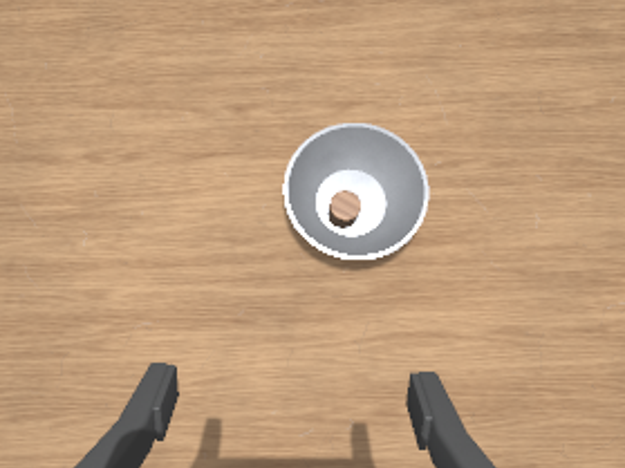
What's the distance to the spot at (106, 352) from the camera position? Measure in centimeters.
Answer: 34.8 cm
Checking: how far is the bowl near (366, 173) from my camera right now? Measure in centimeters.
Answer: 39.1 cm
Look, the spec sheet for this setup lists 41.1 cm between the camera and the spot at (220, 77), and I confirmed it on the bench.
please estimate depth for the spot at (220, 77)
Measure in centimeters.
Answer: 41.1 cm
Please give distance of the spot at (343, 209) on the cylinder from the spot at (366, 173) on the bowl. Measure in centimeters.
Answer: 4.7 cm
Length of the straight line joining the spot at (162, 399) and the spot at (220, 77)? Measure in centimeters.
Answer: 33.4 cm
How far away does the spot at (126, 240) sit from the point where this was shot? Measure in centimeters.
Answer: 37.1 cm
